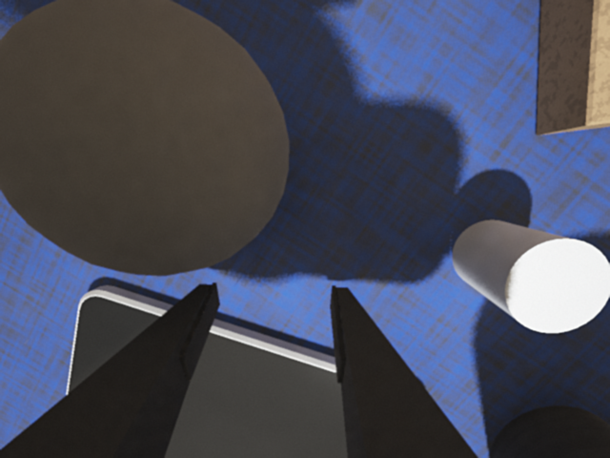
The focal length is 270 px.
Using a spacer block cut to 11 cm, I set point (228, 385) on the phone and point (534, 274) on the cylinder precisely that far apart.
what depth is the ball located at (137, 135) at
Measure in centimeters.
Seen from the camera, the ball located at (137, 135) lies at a depth of 4.1 cm.
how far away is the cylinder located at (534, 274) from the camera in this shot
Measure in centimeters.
The depth of the cylinder located at (534, 274) is 6.9 cm.
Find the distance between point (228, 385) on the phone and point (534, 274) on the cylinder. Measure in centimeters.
A straight line from point (228, 385) on the phone to point (534, 274) on the cylinder would be 11 cm long.
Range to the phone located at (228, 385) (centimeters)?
The distance between the lens and the phone located at (228, 385) is 10.9 cm.
